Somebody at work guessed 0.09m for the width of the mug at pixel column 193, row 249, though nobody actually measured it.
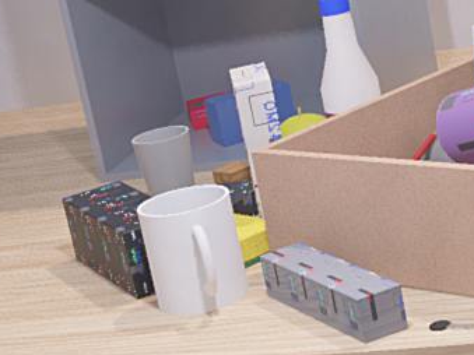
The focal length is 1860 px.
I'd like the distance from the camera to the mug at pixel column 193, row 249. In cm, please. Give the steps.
Actual span ≈ 8.9 cm
Endpoints: (148, 260), (238, 240)
Span in pixels = √((238 − 148)² + (260 − 240)²) = 92 px
Depth = focal length × actual span / span in pixels = 1860 × 8.9 / 92 = 179.9 cm
